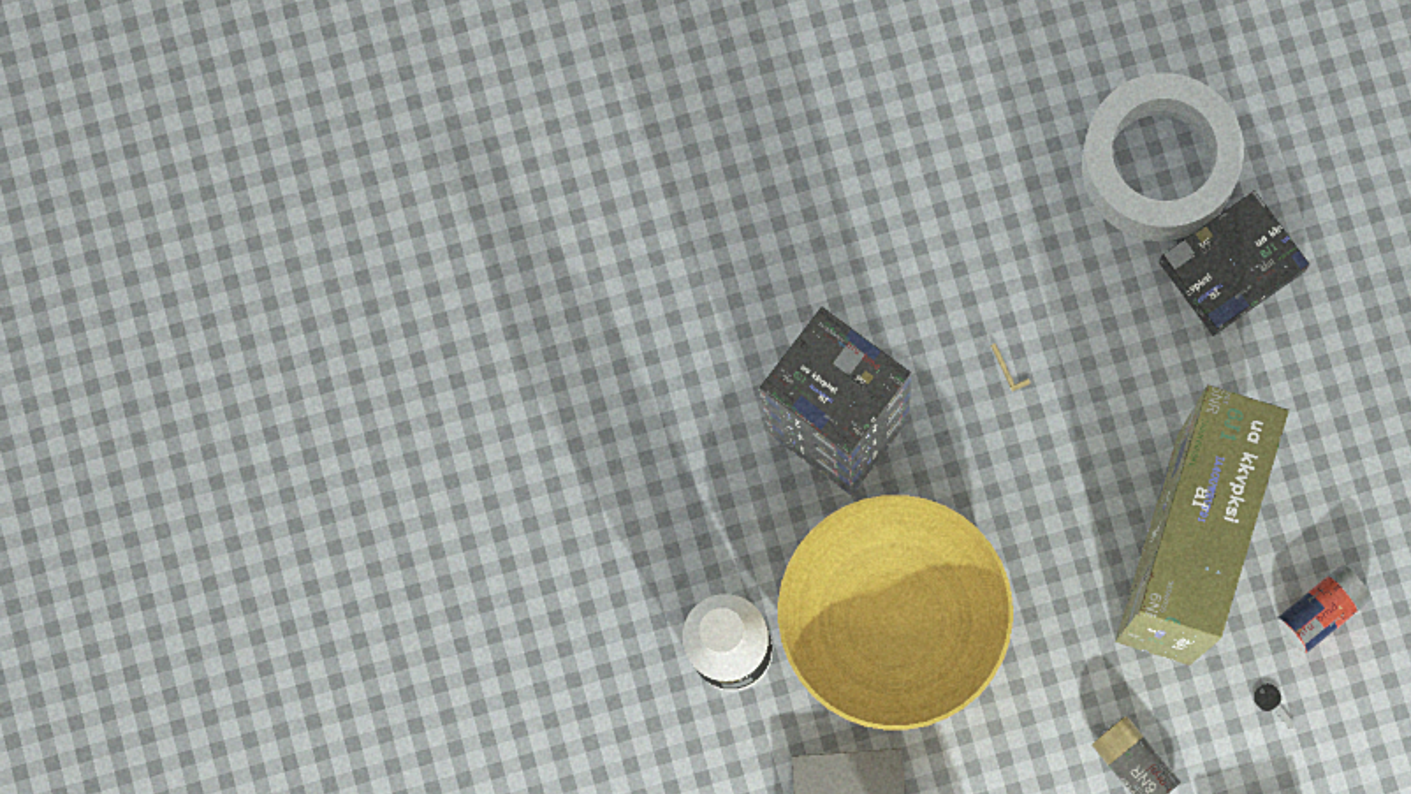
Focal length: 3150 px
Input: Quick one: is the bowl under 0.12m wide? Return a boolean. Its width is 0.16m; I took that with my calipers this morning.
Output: False.
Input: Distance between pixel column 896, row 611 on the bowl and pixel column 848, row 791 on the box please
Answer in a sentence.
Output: Between pixel column 896, row 611 on the bowl and pixel column 848, row 791 on the box, the distance is 0.13m.
